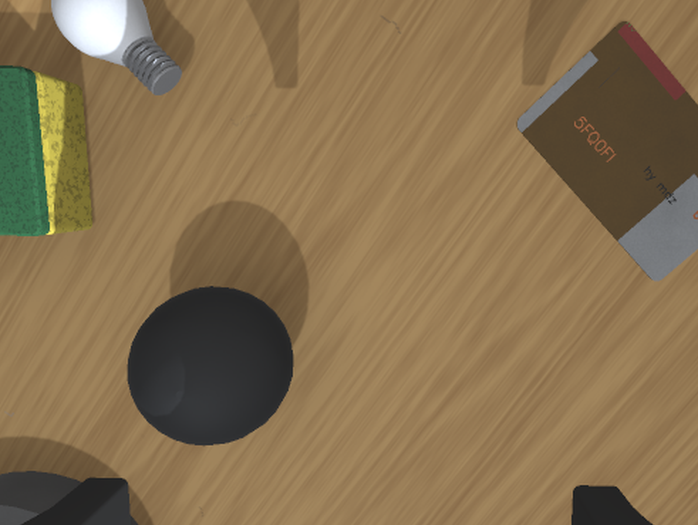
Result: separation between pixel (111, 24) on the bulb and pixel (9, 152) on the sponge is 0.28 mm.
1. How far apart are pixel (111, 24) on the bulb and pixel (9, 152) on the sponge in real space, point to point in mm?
I think there's been a mix-up: it looks like 55 mm, not 0.28 mm.
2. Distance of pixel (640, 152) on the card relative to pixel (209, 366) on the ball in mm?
Close to 174 mm.
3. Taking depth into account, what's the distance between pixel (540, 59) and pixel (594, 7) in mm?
I'd say 26 mm.
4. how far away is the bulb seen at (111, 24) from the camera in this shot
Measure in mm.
177 mm.
